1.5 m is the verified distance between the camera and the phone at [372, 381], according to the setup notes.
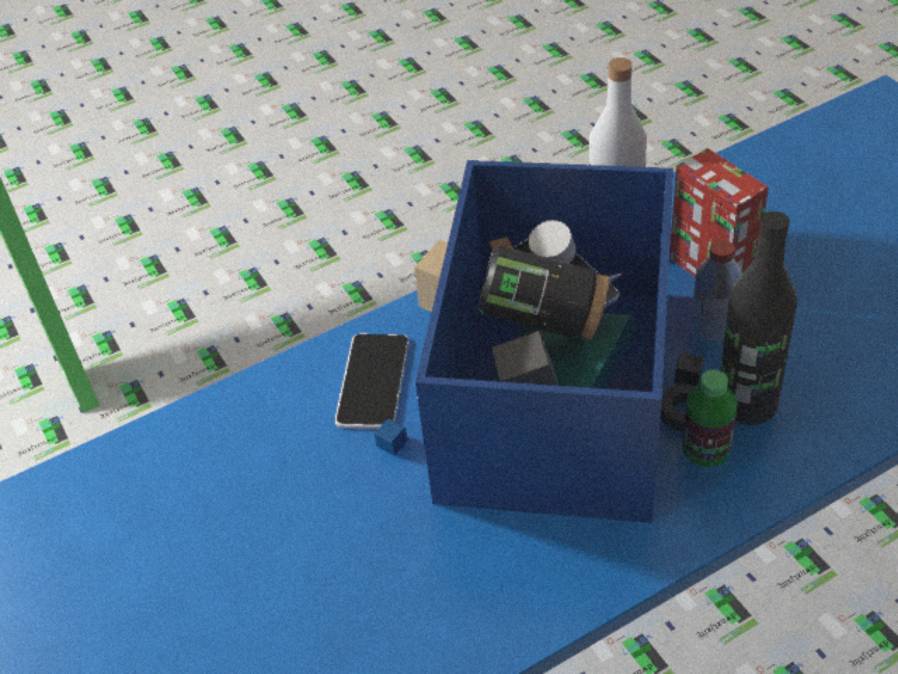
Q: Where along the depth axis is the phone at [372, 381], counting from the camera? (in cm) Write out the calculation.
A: Distance ≈ 150.0 cm (your figure)
So the depth is 150.0 cm.
